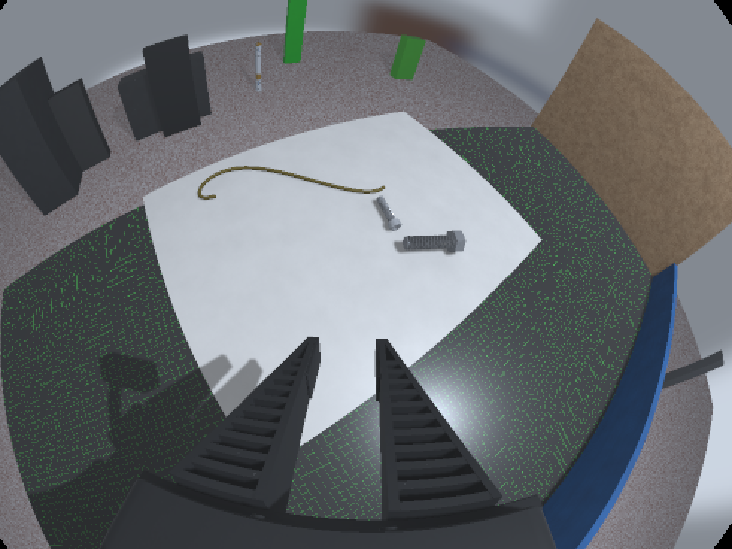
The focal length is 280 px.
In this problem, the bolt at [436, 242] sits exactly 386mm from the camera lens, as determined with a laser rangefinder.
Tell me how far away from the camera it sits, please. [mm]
386mm
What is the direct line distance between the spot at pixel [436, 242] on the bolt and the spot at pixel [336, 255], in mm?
142mm
